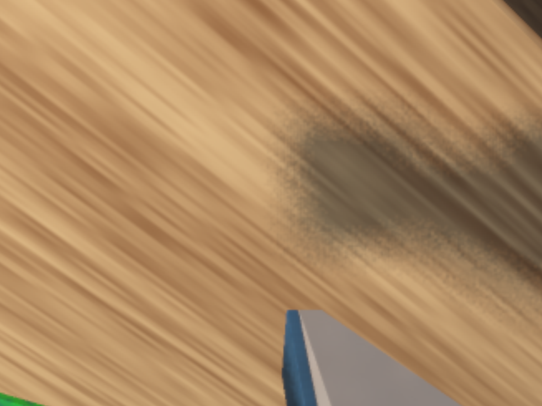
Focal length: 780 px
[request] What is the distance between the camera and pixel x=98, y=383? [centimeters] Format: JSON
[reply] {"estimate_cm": 29.5}
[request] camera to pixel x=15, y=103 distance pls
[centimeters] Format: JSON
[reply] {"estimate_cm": 23.2}
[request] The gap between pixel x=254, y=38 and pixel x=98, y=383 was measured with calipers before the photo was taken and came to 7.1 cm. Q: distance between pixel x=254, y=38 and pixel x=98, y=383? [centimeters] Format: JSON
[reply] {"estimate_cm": 7.1}
